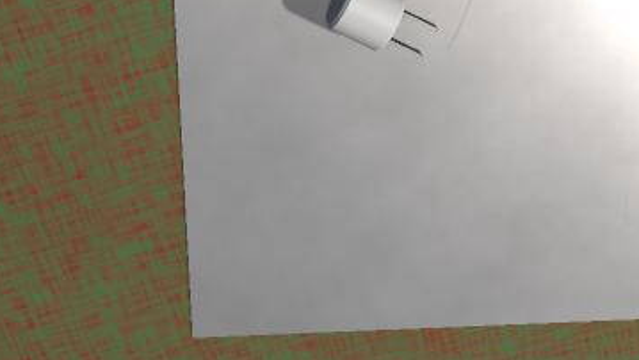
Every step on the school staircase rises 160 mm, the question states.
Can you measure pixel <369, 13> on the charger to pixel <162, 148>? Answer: around 115 mm
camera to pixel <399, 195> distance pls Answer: around 514 mm
